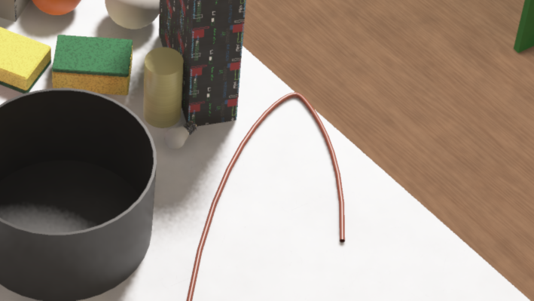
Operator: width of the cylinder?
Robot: roughly 0.04 meters
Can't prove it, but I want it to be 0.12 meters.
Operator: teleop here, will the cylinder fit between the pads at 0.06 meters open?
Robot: yes
